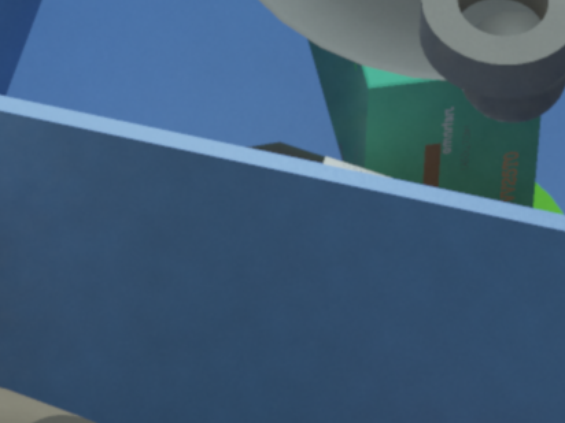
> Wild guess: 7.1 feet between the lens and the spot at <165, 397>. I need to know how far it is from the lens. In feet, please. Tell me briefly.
5.3 feet.
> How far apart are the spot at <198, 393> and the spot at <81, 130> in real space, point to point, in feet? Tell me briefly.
Estimated: 0.5 feet.
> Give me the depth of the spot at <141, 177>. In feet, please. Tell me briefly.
Depth: 4.9 feet.
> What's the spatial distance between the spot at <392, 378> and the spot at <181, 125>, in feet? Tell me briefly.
Around 0.8 feet, point to point.
